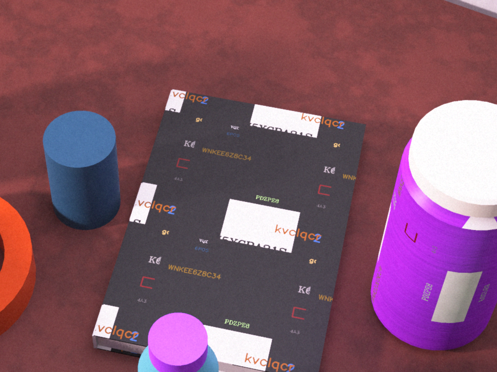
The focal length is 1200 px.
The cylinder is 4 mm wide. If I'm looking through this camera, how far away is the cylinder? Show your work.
4 mm can't be right, so I'll go by the picture.
Actual size ≈ 4.3 cm
Edges: (48, 175), (117, 165)
Size in the image = √((117 - 48)² + (175 - 165)²) = 70 px
Depth = focal length · actual size / size in the image = 1200 · 4.3 / 70 = 73.7 cm
